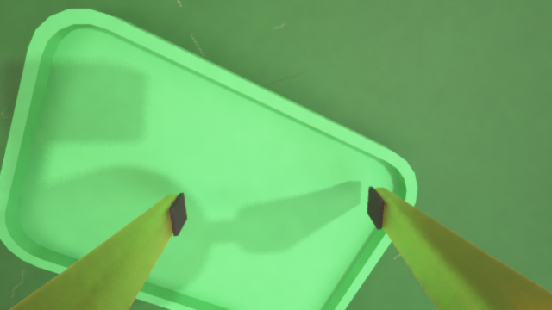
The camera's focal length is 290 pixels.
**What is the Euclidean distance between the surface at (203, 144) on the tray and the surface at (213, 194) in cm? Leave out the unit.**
2.7

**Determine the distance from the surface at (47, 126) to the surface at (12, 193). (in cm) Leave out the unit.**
3.7

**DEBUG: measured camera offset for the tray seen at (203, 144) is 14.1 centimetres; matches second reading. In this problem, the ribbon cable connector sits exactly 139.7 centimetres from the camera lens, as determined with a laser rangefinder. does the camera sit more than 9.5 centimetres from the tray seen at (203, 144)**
Yes

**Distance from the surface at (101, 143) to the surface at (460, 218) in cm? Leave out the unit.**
19.3

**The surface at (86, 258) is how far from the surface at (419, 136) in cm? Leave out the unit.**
14.9

